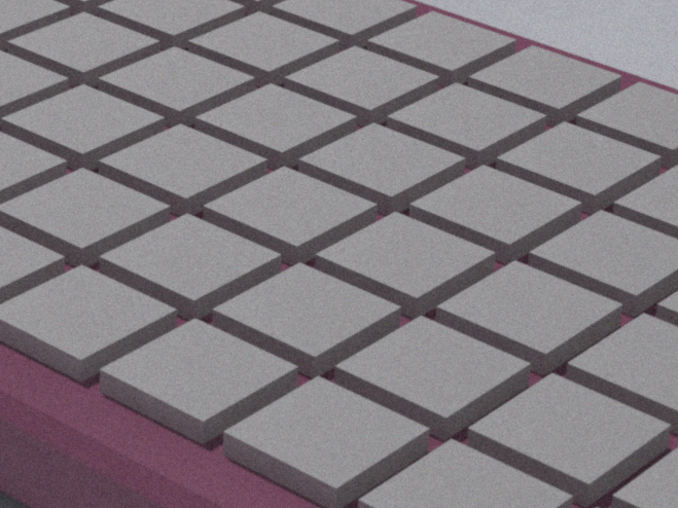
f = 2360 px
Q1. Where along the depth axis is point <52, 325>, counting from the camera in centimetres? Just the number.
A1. 27.6

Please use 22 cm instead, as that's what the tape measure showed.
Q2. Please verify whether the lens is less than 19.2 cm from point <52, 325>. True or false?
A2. False.

